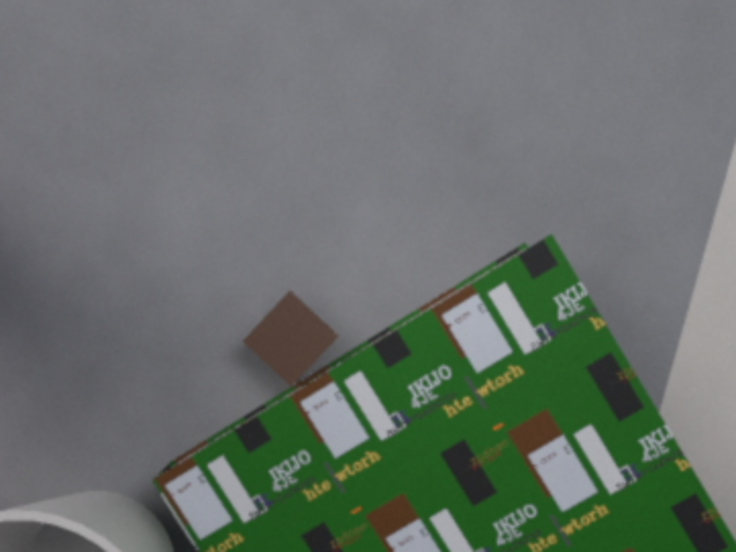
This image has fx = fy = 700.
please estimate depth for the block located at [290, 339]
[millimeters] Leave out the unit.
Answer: 266
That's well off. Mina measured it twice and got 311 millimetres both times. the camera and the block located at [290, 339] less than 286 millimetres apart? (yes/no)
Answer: No.
